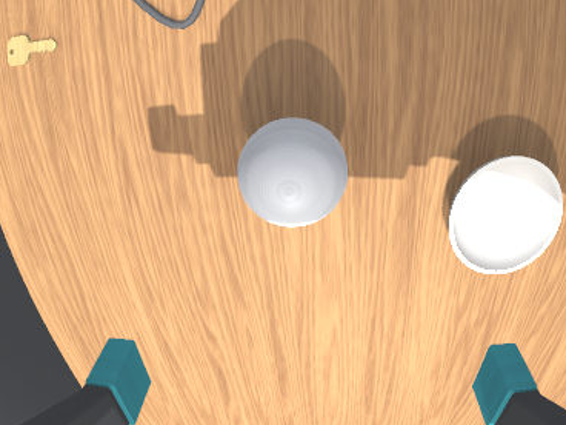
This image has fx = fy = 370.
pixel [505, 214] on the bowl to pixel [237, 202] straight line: 175 mm
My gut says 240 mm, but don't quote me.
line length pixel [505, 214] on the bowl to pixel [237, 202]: 175 mm
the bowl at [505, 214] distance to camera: 217 mm
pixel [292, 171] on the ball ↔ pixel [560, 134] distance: 179 mm
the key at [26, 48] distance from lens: 194 mm
